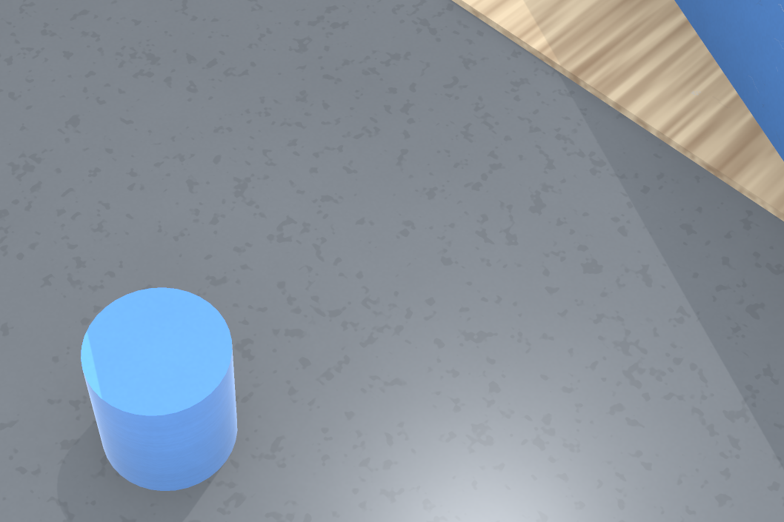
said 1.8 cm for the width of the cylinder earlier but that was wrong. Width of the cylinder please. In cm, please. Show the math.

Distance from the camera ≈ 19.2 cm
Edge pixels: (92, 406), (233, 371)
Apparent size = √((233 − 92)² + (406 − 371)²) = 145 px
Focal length ≈ 1200 px
True size = distance from the camera × apparent size / focal length = 19.2 × 145 / 1200 = 2.3 cm
